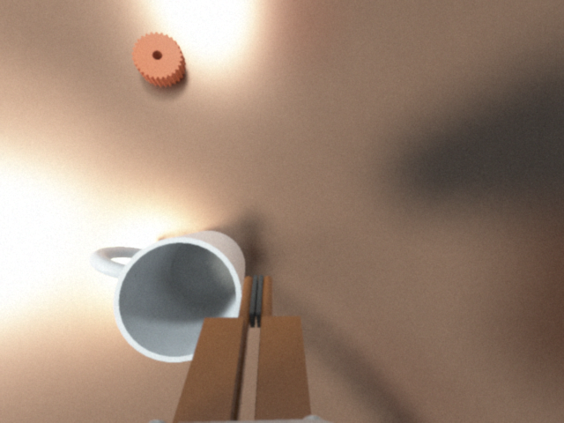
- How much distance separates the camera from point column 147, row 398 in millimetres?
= 245
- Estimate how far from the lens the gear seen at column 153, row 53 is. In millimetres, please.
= 244
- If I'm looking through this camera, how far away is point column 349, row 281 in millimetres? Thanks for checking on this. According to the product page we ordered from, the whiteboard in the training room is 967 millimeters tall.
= 272
